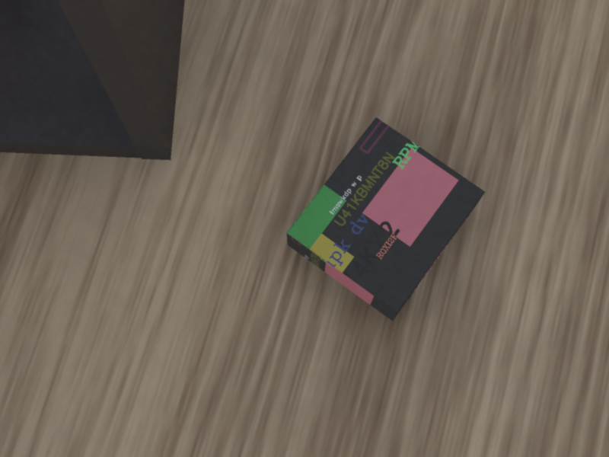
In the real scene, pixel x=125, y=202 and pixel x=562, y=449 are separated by 0.27 meters, point to point.
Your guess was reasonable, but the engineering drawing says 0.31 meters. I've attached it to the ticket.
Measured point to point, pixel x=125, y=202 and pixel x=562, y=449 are 0.31 meters apart.
